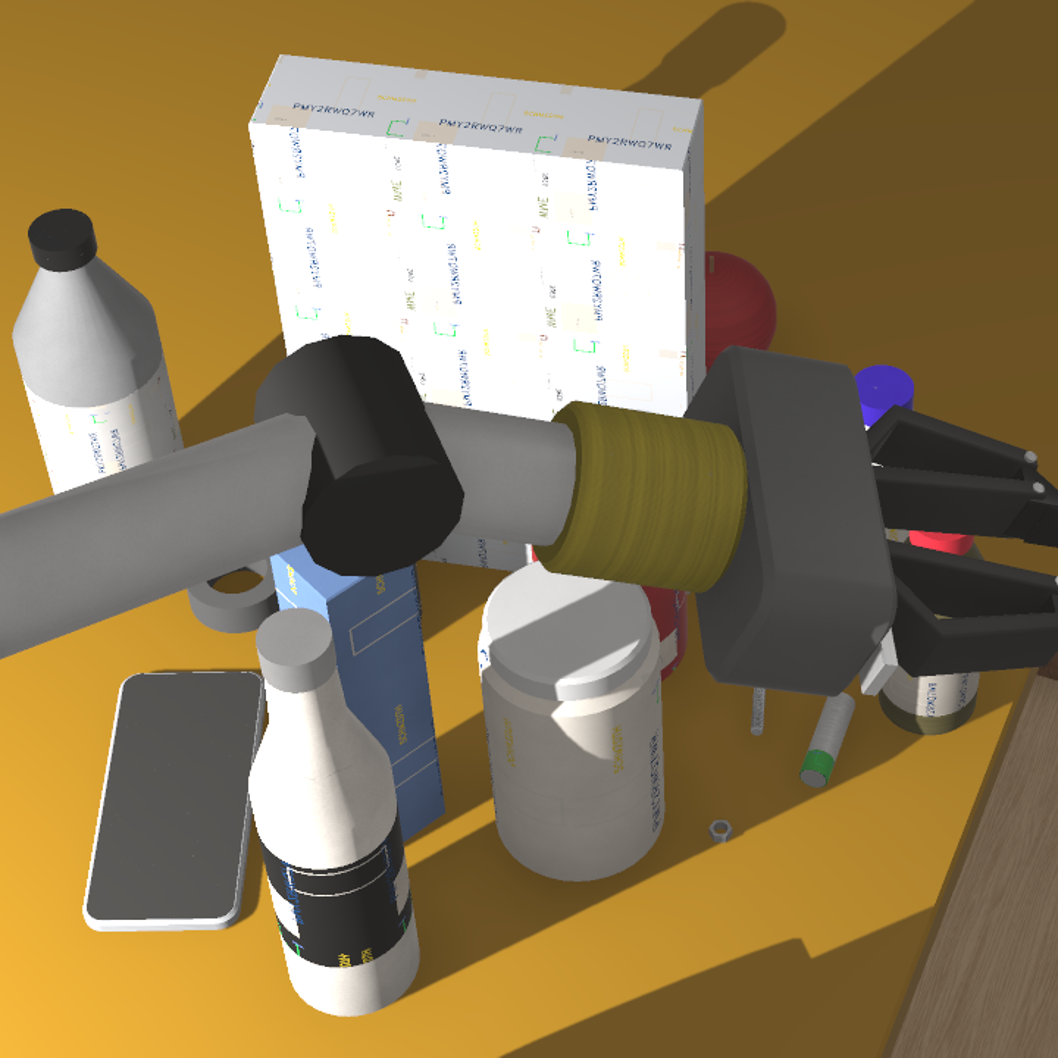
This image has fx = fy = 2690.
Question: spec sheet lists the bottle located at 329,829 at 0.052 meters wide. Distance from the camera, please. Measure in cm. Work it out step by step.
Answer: Actual span = 5.2 cm (as stated)
Edge pixels: (257, 826), (395, 796)
Apparent span = sqrt((395 - 257)**2 + (826 - 796)**2) = 141 px
Distance from the camera = focal length * actual span / apparent span = 2690 * 5.2 / 141 = 99.2 cm
